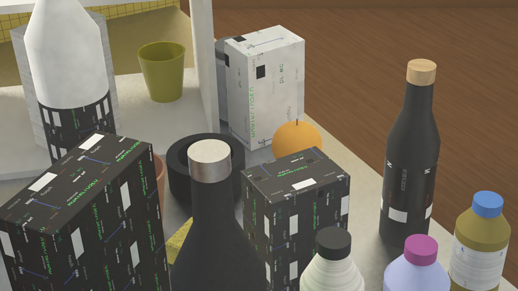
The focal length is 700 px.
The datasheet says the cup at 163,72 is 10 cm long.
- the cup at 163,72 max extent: 10 cm
